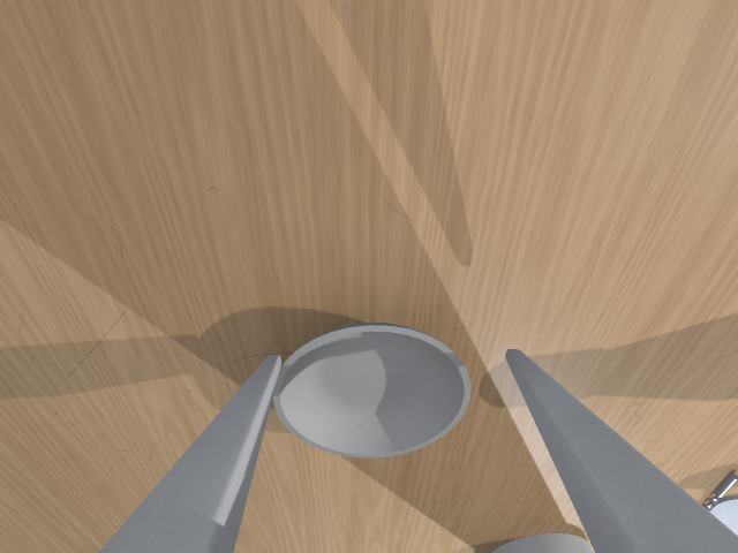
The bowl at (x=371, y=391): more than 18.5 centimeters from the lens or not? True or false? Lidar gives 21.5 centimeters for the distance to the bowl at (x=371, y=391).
true
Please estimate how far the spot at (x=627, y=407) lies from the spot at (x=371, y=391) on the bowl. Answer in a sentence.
The vector from the spot at (x=371, y=391) on the bowl to the spot at (x=627, y=407) has a length of 20 centimeters.
